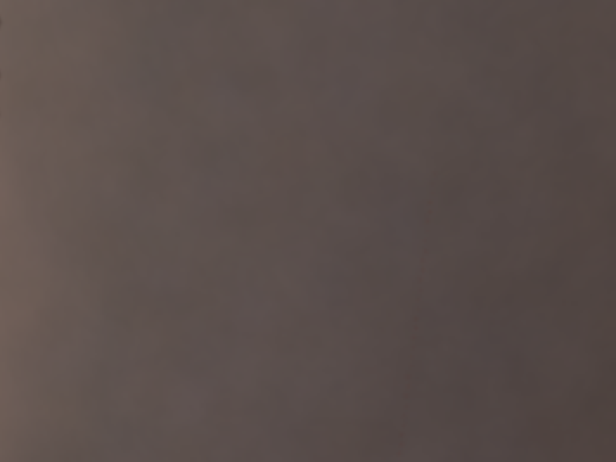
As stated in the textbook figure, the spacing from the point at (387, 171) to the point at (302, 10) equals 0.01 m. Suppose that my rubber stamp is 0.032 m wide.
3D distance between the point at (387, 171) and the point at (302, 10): 0.01 m
